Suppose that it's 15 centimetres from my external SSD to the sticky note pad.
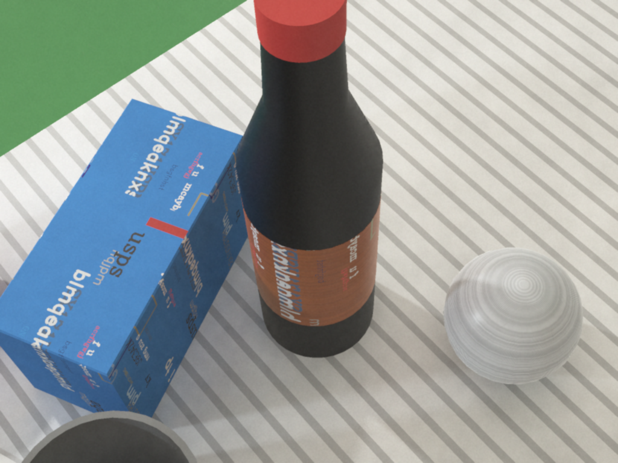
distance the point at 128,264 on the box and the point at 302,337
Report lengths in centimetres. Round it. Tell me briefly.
Approximately 10 centimetres.

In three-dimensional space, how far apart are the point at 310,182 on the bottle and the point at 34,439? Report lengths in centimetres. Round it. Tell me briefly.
That's roughly 22 centimetres.

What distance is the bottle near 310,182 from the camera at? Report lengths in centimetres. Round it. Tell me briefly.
It's roughly 34 centimetres from the lens.

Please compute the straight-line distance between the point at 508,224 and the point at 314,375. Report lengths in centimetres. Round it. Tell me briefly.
Roughly 14 centimetres in a straight line.

